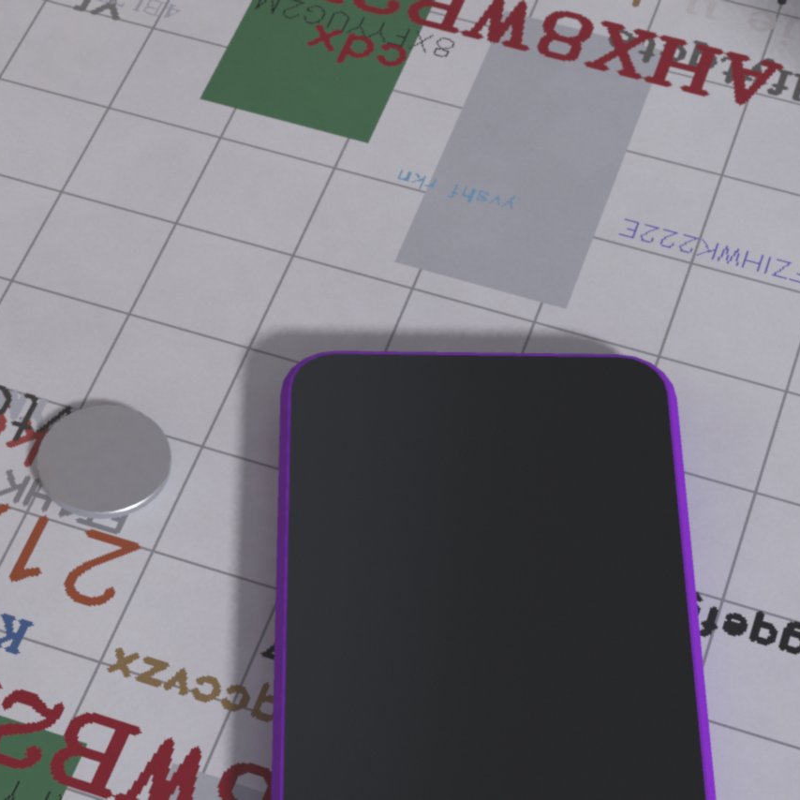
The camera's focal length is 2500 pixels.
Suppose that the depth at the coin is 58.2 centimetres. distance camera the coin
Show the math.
Depth = 58.2 cm (from the question)
There's nothing to calculate: the depth is 58.2 cm.
